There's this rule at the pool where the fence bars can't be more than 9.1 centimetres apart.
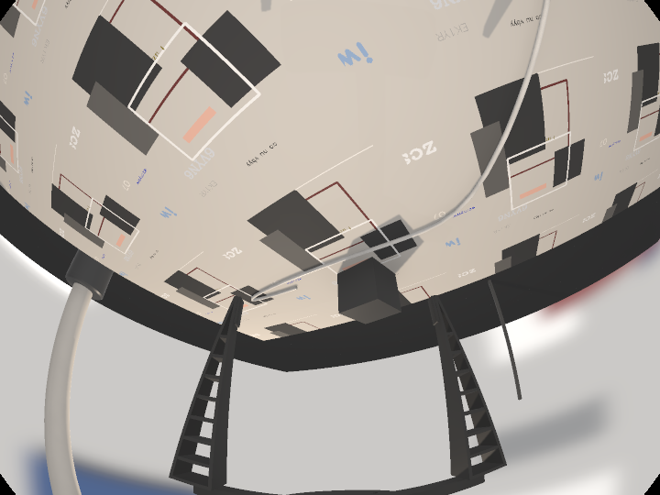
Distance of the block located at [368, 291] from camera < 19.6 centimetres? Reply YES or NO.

NO.

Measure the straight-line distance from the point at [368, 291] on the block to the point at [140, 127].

It comes to 23.6 centimetres.

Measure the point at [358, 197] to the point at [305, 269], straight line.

~11.1 centimetres

